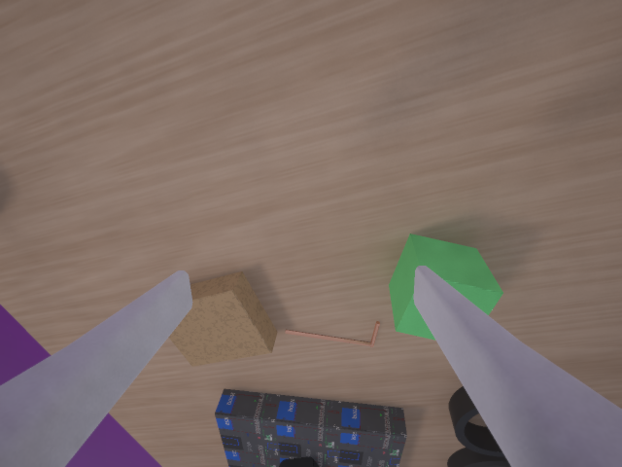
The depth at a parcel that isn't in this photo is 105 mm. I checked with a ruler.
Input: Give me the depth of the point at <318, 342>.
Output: Looks like 299 mm.
